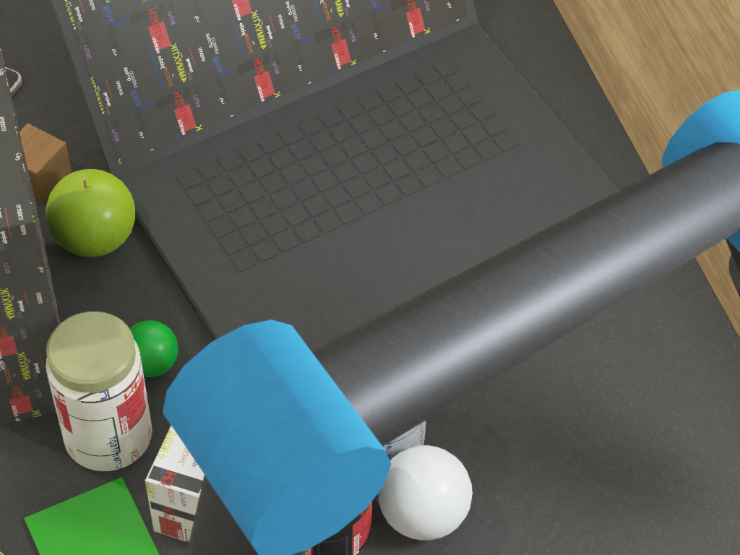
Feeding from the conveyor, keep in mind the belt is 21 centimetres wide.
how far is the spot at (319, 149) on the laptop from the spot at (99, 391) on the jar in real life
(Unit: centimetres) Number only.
34
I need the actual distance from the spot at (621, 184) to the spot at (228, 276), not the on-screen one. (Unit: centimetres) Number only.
34
